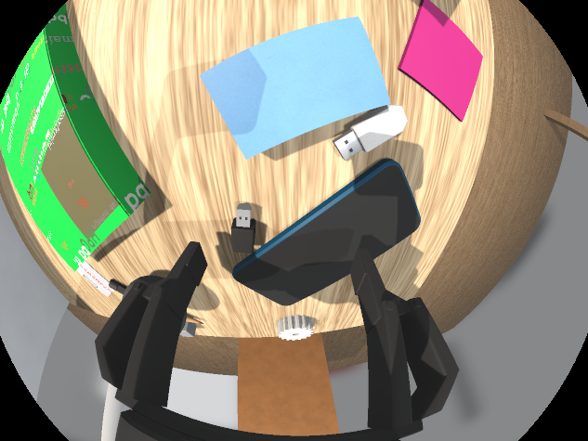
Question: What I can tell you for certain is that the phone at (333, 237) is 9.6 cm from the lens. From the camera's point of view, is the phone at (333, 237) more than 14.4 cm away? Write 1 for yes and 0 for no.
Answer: 0

